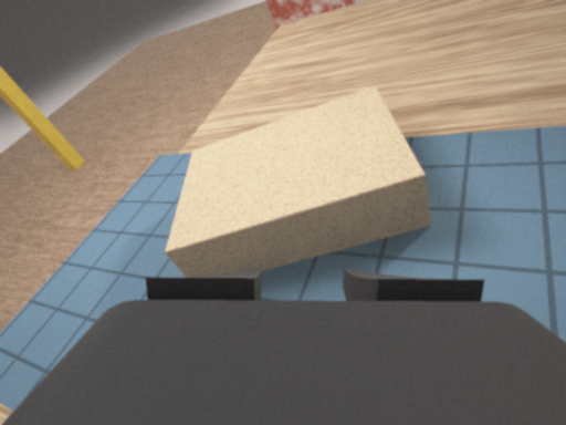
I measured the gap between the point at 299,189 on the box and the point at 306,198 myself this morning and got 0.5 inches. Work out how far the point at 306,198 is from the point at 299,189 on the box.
0.5 inches

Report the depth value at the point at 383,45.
about 19.1 inches

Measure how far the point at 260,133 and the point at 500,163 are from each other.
about 7.8 inches

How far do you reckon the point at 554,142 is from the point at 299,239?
about 7.9 inches

